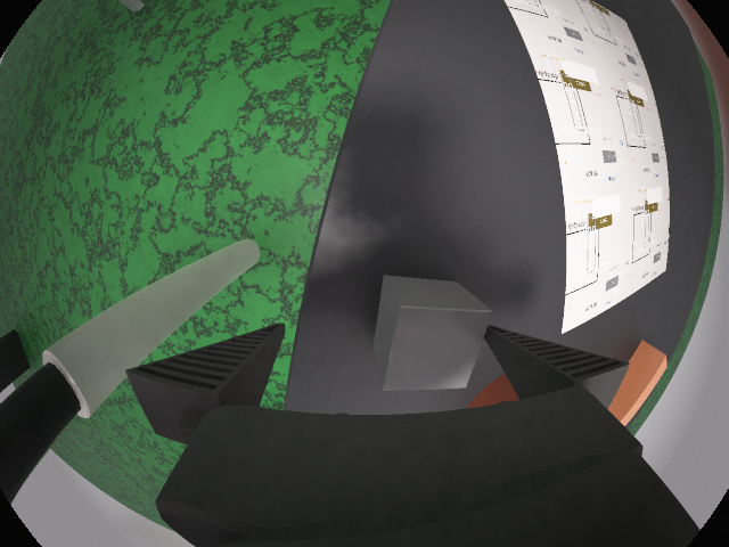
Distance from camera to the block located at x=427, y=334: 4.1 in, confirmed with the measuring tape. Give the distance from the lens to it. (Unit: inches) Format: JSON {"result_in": 4.1}
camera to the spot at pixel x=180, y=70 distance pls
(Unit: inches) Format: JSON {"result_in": 23.3}
